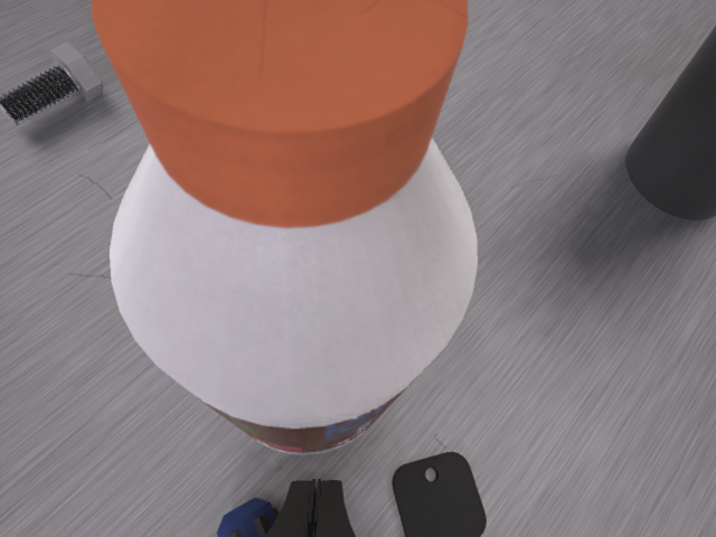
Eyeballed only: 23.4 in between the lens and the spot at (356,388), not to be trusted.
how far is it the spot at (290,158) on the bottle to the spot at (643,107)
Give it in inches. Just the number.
9.6

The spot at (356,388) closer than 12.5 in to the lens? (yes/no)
yes

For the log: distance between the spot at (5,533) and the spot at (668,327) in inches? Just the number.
8.8

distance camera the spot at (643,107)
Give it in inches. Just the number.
8.7

